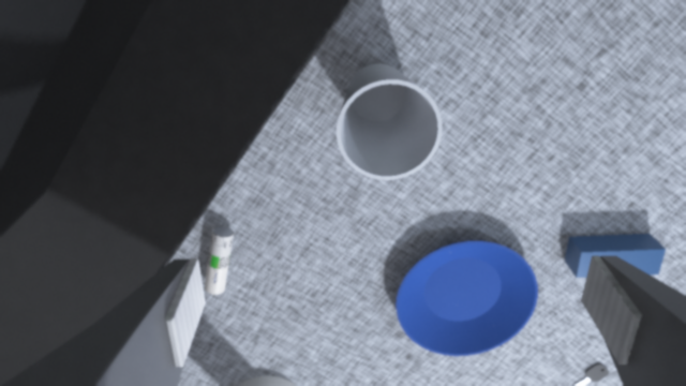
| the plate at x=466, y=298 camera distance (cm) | 59.8 |
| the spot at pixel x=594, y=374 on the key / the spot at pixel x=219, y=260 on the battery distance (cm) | 46.3 |
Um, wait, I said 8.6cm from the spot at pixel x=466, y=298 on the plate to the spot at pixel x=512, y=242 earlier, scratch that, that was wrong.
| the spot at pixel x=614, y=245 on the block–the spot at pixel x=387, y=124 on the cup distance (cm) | 26.7 |
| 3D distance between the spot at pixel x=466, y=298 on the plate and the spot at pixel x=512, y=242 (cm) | 8 |
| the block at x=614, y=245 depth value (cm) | 55.4 |
